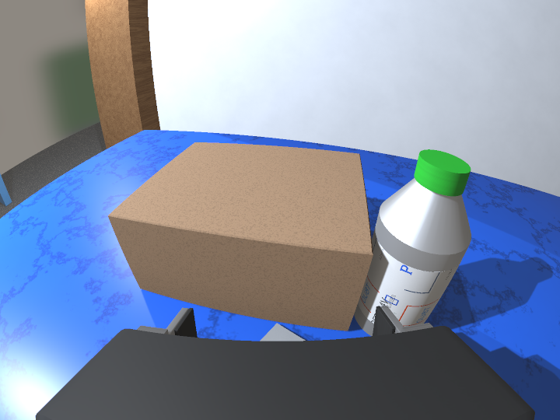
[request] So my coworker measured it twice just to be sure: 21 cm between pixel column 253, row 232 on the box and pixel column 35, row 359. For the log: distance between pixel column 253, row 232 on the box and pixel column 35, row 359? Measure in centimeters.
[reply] It's 21 cm.
